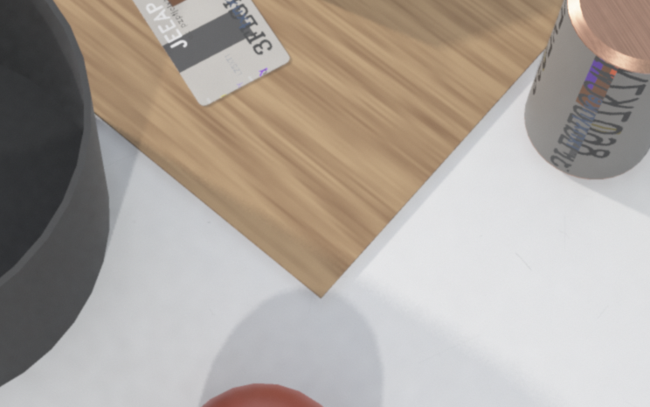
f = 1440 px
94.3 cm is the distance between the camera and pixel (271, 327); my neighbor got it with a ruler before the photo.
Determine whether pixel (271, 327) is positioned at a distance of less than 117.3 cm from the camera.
Yes.
